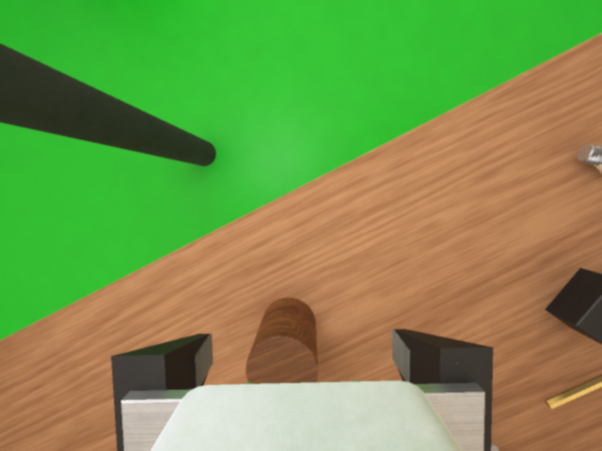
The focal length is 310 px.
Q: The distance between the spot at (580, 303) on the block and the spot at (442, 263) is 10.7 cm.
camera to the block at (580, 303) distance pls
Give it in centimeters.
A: ~24.6 cm.
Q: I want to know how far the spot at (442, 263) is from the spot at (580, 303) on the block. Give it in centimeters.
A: 10.7 cm.
